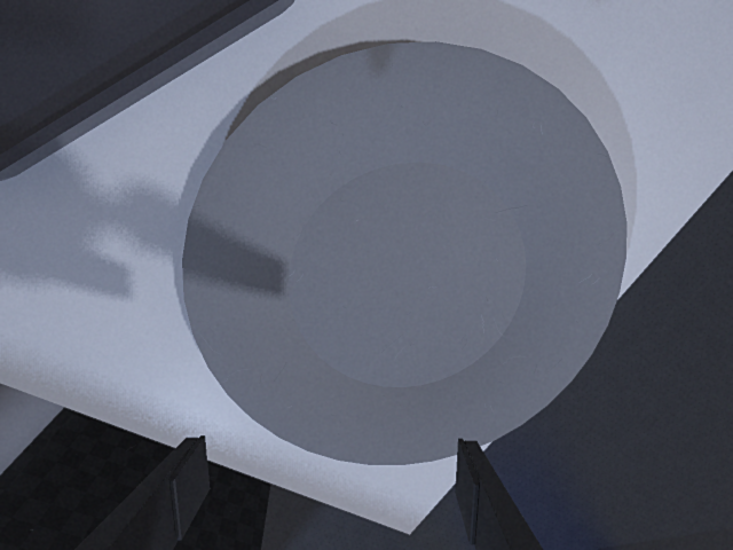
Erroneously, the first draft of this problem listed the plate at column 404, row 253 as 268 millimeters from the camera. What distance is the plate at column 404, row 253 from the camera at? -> 198 millimeters
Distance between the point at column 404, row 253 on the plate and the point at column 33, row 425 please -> 544 millimeters
